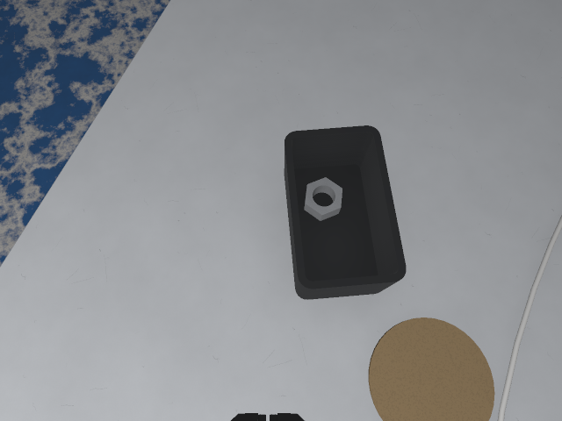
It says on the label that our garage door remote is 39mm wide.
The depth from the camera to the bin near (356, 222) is 358mm.
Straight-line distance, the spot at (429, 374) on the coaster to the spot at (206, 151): 281mm.
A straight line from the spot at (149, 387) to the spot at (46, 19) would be 1401mm long.
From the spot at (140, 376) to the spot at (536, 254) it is 359mm.
